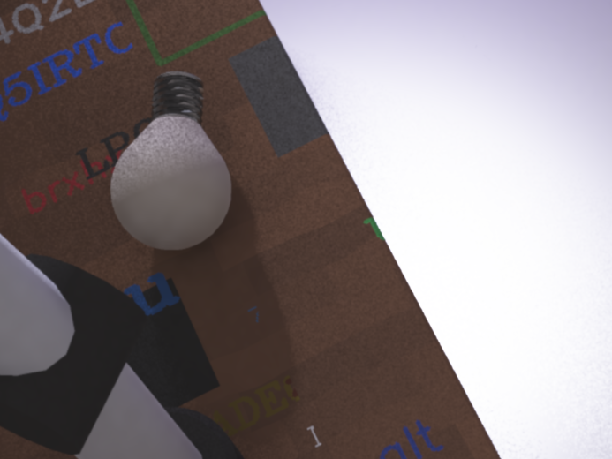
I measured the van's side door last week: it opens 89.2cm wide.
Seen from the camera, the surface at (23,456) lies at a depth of 89.7cm.
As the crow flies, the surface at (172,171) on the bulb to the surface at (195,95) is 6.1cm.
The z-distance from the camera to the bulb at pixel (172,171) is 88.1cm.
